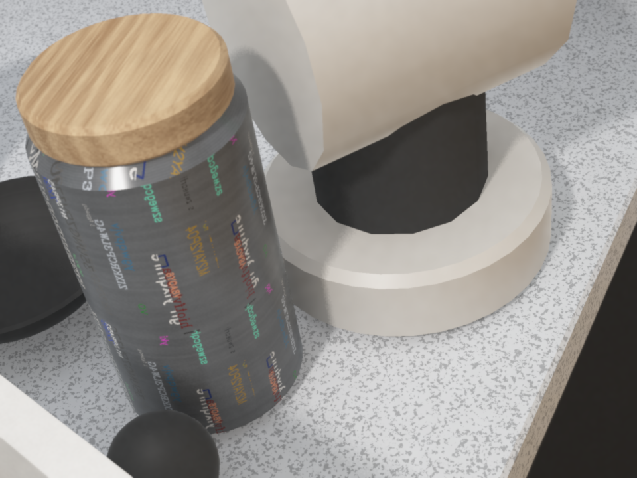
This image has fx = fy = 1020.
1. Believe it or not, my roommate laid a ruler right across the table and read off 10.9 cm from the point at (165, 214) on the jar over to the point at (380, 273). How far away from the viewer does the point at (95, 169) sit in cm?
30.4
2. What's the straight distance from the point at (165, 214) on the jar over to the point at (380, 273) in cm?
10.9
